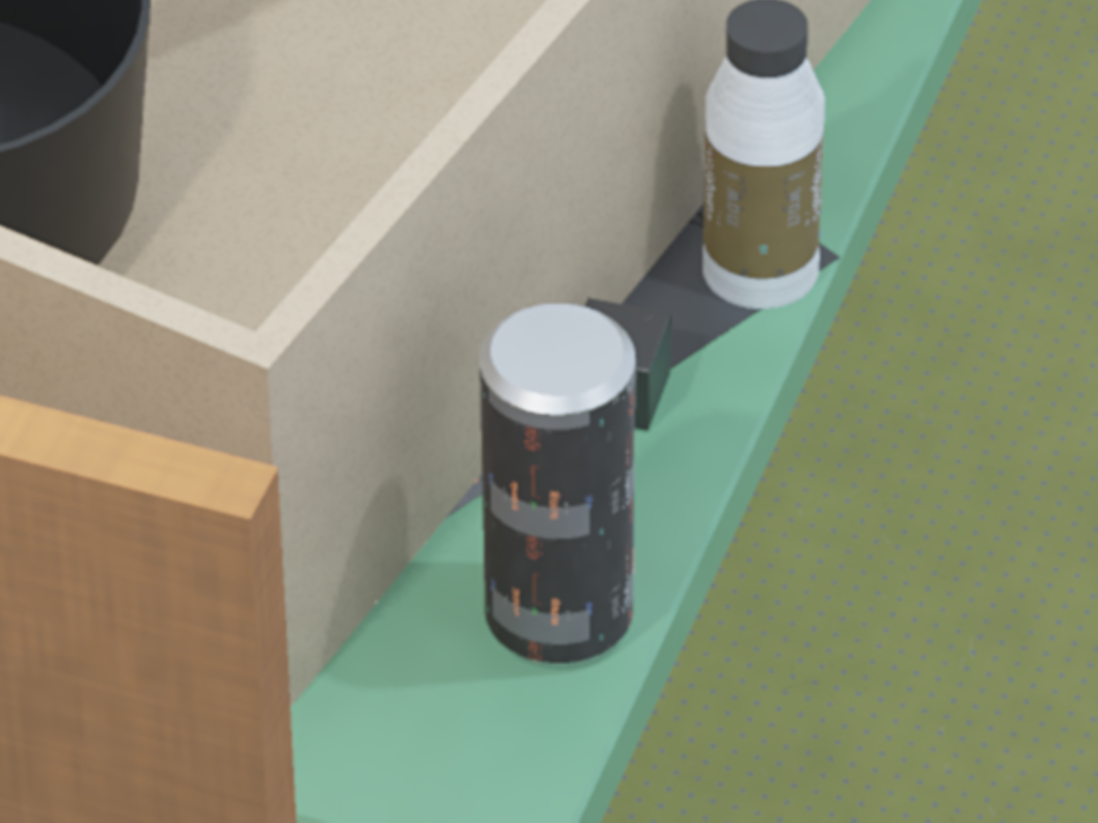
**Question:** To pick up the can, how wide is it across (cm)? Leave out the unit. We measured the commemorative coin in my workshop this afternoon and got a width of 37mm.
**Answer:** 5

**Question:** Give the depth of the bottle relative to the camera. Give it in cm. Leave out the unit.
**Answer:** 214

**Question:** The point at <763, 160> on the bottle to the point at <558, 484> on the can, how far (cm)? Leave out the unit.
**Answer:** 20

